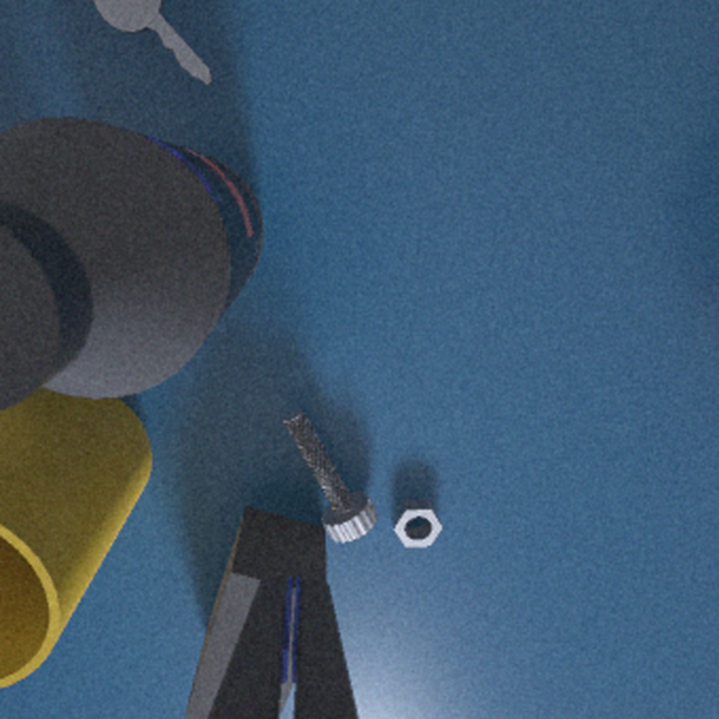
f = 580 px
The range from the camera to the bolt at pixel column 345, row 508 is 249 millimeters.
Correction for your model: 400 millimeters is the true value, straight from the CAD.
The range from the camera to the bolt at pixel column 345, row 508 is 400 millimeters.
